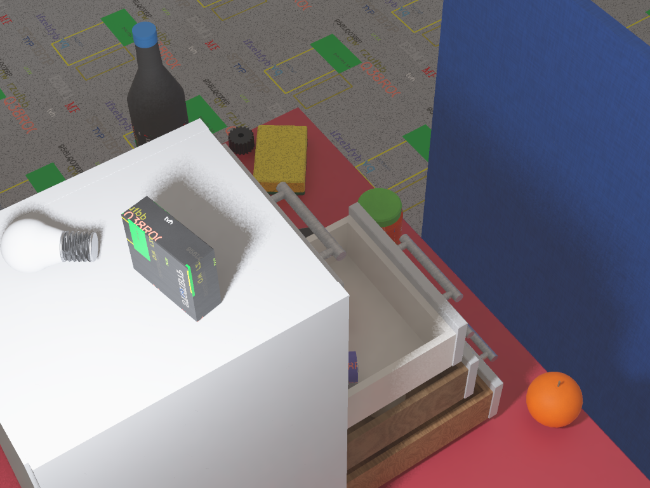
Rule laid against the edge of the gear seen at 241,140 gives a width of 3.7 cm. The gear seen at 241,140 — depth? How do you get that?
True size ≈ 3.7 cm, as given
Endpoints: (228, 141), (253, 139)
Size in the image = √((253 - 228)² + (141 - 139)²) = 25 px
Focal length ≈ 1120 px
Depth = focal length · true size / size in the image = 1120 · 3.7 / 25 = 165.8 cm
